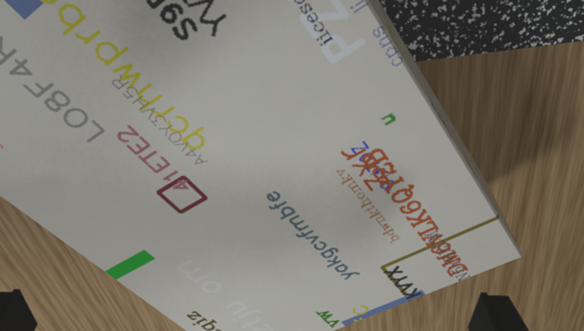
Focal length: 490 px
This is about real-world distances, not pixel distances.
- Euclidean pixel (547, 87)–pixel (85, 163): 7 inches
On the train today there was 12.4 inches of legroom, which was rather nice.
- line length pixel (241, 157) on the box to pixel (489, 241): 3.9 inches
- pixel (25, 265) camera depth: 10.3 inches
